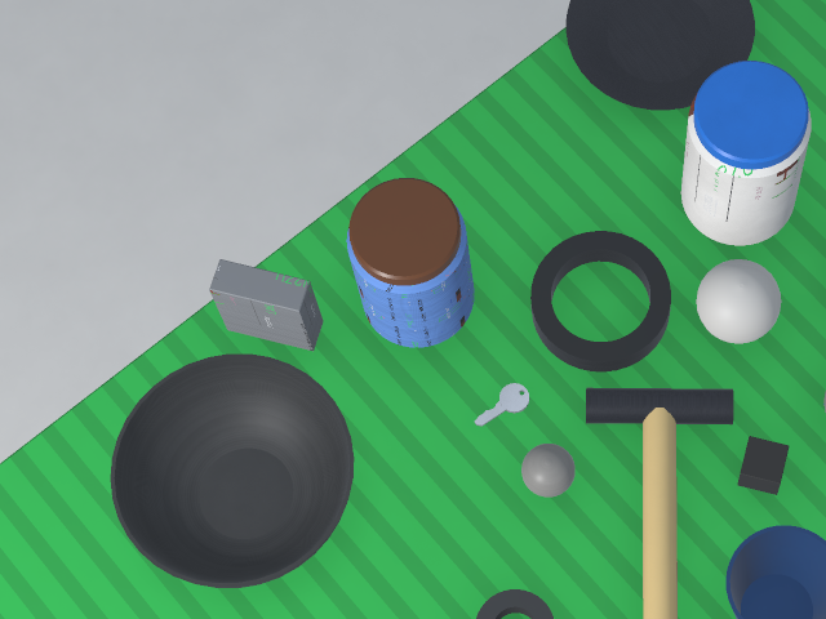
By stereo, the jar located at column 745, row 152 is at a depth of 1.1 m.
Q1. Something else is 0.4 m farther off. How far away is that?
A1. 1.5 m

